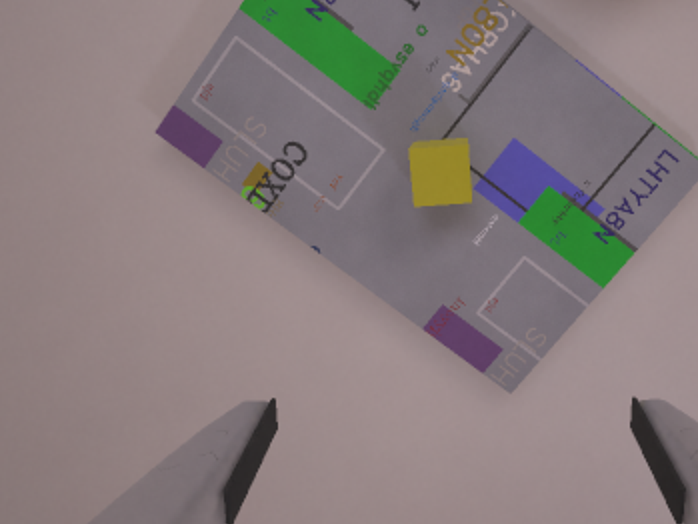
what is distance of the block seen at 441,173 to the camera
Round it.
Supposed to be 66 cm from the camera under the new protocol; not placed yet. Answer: About 27 cm from the camera.
